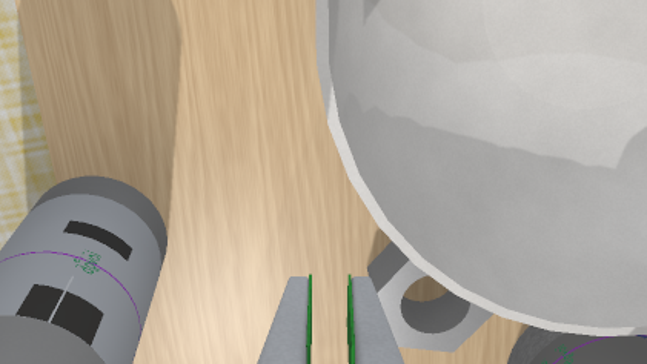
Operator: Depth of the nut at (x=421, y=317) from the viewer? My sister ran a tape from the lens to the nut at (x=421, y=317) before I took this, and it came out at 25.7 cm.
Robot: 25.7 cm
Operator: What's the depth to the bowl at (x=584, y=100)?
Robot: 23.3 cm
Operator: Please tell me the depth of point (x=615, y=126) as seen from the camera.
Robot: 23.6 cm
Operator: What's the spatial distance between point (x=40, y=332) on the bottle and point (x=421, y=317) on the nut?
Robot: 14 cm
